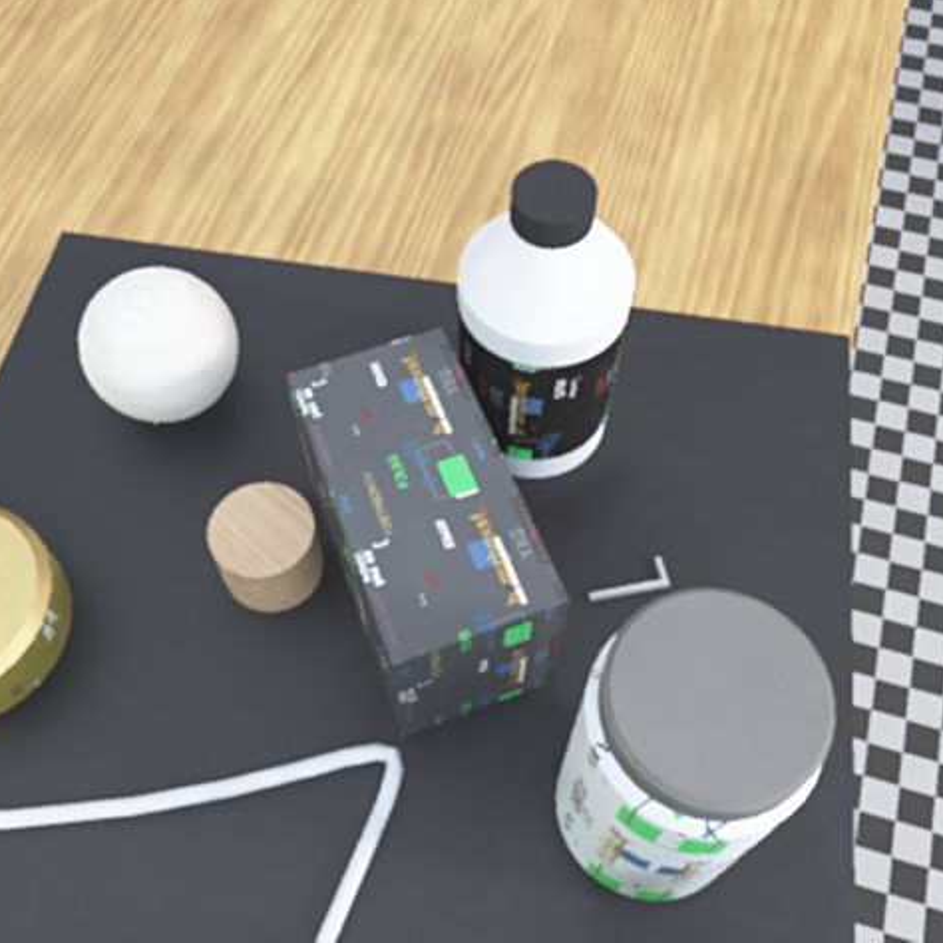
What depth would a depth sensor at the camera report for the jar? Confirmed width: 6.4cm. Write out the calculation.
Actual span ~ 6.4 cm (your figure)
Endpoints: (599, 655), (770, 827)
Span in pixels = sqrt((770 - 599)**2 + (827 - 655)**2) = 243 px
Focal length ~ 1090 px
Depth = focal length * actual span / span in pixels = 1090 * 6.4 / 243 = 28.7 cm
